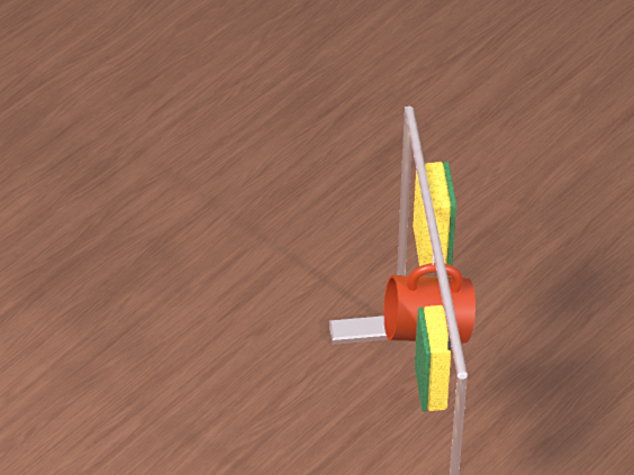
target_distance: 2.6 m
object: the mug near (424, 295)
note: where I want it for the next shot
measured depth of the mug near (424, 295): 2.5 m
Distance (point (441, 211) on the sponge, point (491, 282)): 0.4 m
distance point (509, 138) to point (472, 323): 0.6 m
